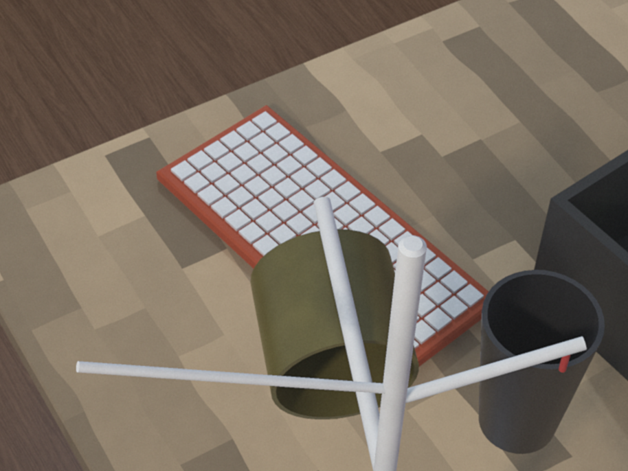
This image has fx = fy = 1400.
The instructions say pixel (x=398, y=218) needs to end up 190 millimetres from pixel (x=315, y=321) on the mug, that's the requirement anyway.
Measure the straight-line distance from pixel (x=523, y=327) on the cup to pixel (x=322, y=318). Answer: 119 millimetres
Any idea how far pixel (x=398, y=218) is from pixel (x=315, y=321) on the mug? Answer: 413 millimetres
